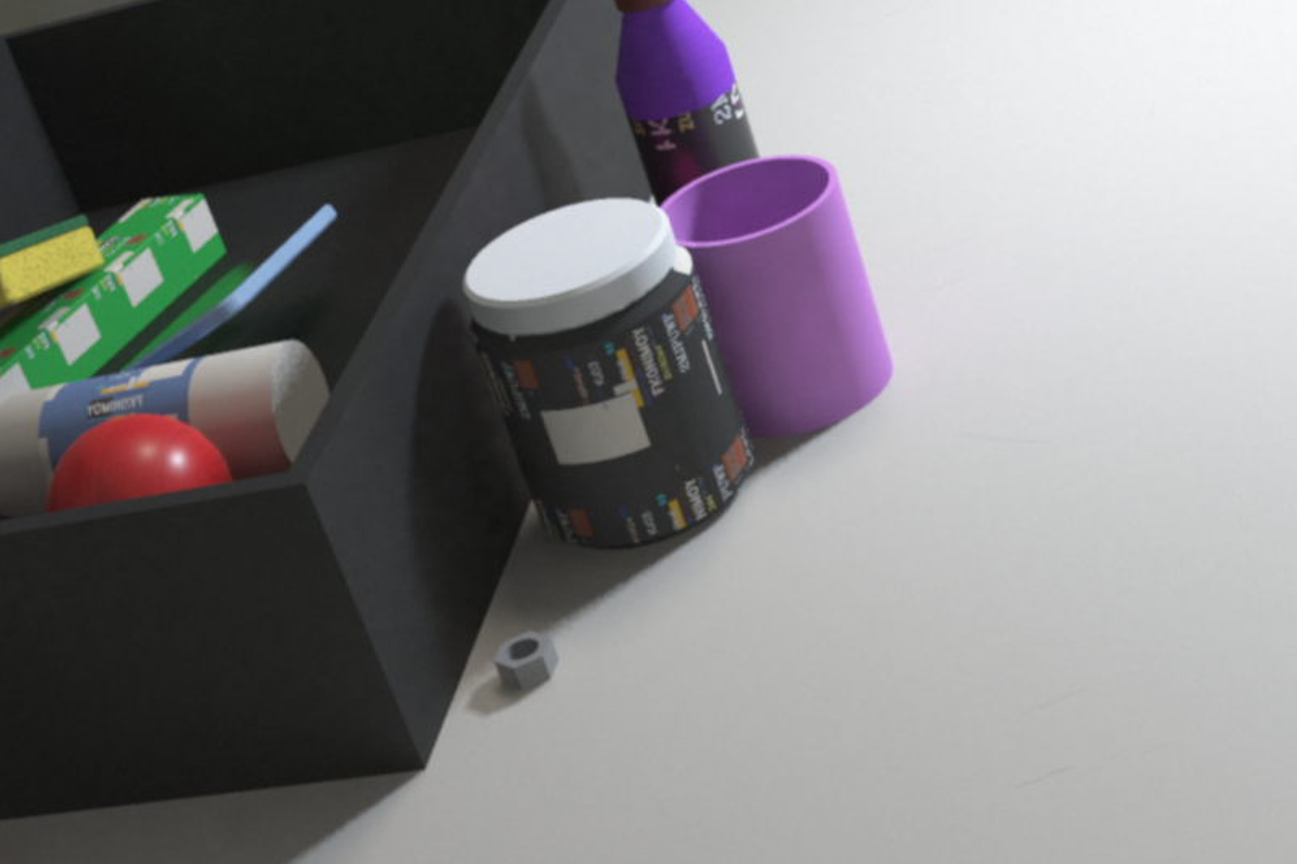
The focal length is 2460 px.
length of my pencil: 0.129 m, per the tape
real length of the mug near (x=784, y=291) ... 0.114 m
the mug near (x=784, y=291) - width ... 0.064 m
